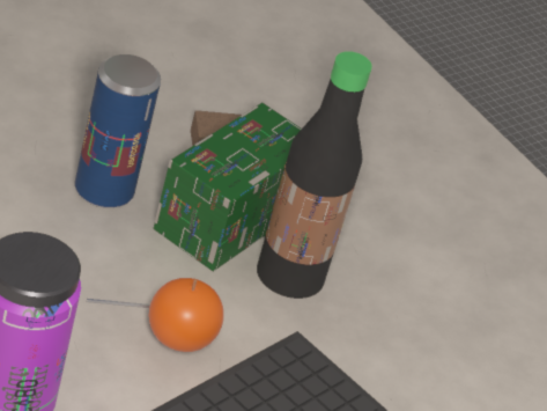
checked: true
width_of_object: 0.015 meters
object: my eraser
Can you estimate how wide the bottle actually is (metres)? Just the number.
0.06
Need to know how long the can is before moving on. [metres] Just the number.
0.14
